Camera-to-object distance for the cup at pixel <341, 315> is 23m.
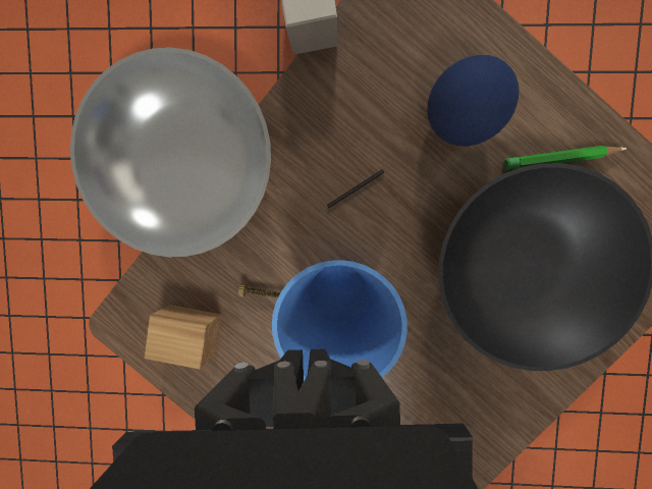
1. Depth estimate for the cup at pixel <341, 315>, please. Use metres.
I think there's been a mix-up: it looks like 0.245m, not 23m.
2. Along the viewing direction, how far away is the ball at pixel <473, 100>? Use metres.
The ball at pixel <473, 100> sits about 0.179m away.
